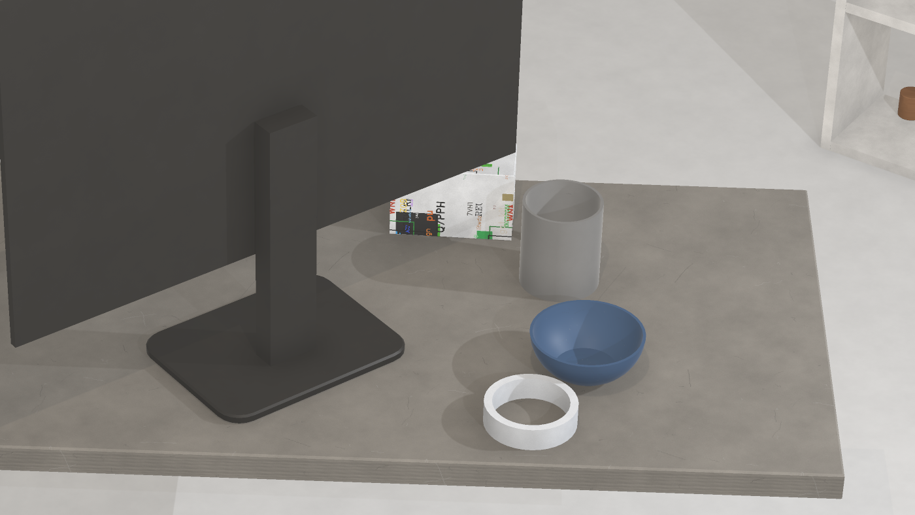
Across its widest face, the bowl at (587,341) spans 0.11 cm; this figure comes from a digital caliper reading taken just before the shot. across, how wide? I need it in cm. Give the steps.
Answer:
0.11 cm can't be right, so I'll go by the picture.
Distance from the camera: about 321.3 cm
Edges: (531, 343), (644, 343)
Size in the image = 644 - 531 = 113 px
Focal length: about 3240 px
True size = distance from the camera * size in the image / focal length = 321.3 * 113 / 3240 = 11.2 cm
